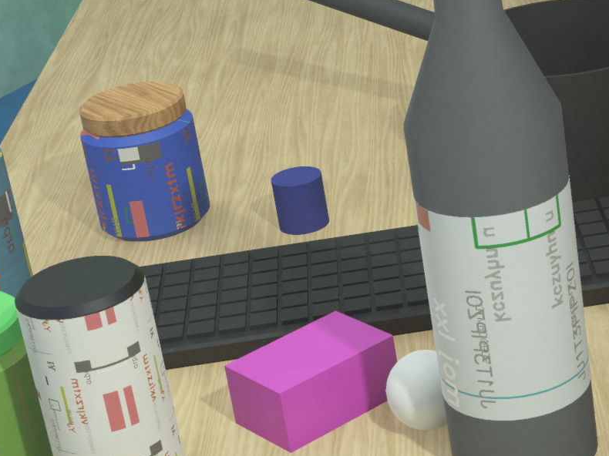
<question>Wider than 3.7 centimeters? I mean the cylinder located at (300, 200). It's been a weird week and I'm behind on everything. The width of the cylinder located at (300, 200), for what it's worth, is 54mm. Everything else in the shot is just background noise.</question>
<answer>yes</answer>
